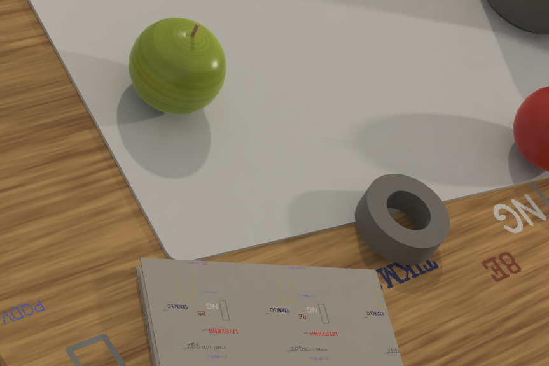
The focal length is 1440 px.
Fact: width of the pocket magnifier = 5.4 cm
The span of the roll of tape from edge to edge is 6 cm.
